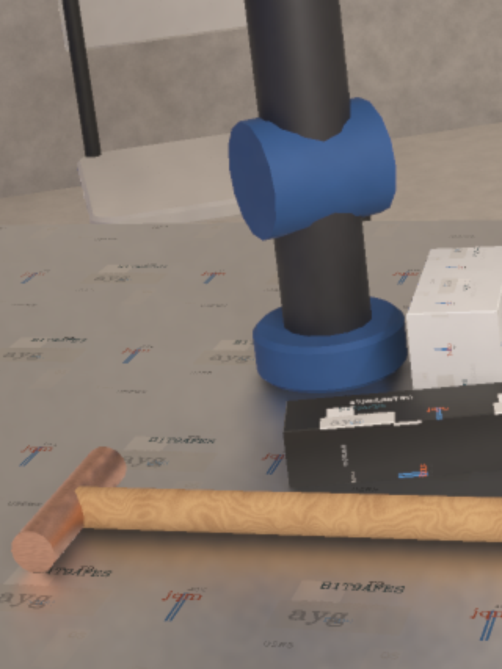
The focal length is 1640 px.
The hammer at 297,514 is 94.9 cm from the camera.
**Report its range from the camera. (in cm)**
94.9 cm

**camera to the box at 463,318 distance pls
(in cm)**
~106.4 cm

